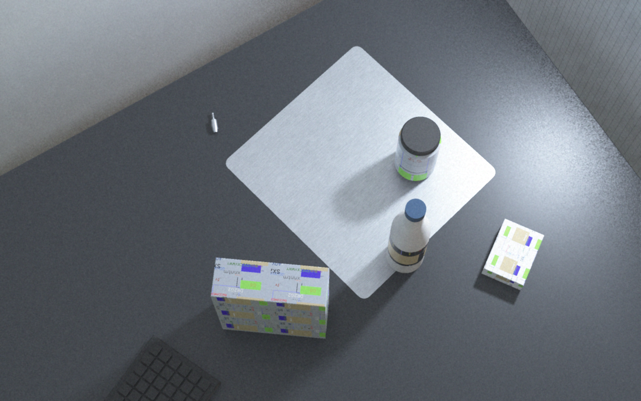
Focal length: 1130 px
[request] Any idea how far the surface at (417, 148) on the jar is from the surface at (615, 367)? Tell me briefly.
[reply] The distance is about 0.46 metres.
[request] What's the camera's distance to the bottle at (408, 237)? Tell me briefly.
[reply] Approximately 1.67 metres.
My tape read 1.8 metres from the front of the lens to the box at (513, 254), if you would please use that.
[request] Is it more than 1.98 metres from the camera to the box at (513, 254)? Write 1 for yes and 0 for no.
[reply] 0
